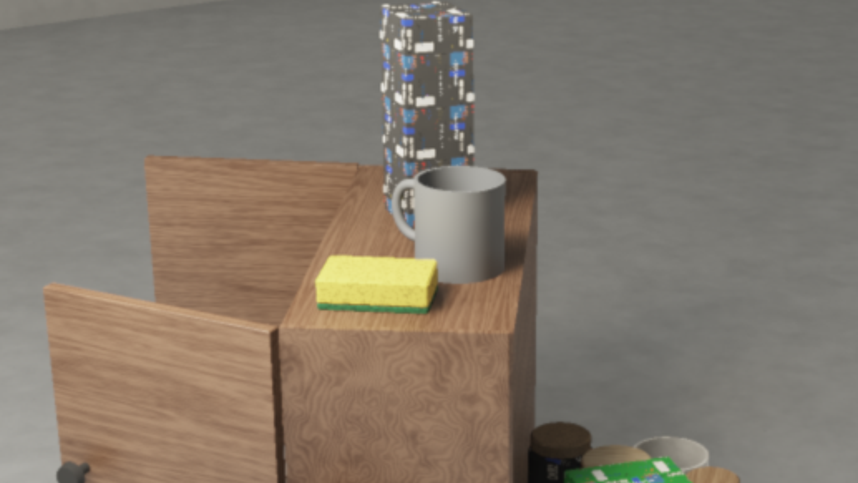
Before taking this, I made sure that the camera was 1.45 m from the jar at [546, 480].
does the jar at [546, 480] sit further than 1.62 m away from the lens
no

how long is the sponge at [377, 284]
0.08 m

